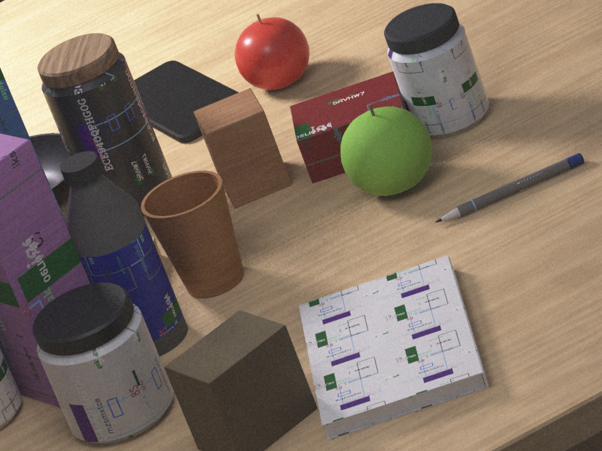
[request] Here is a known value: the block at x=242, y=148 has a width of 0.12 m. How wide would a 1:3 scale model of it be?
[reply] That would be 0.04 m.
